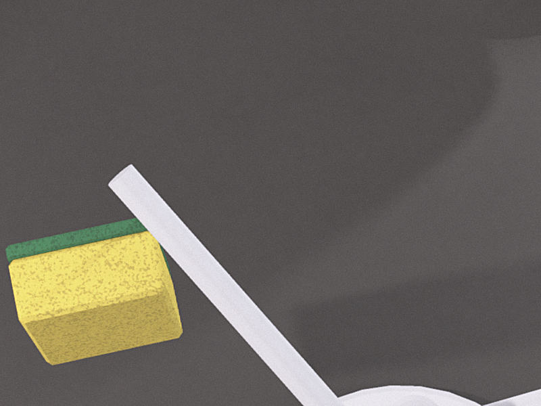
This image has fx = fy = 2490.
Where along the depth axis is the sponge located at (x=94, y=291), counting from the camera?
The sponge located at (x=94, y=291) sits about 38.7 inches away.

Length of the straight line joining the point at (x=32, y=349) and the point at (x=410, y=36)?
The distance is about 9.4 inches.

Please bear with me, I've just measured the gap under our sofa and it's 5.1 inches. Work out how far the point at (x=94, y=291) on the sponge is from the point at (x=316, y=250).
About 9.2 inches.

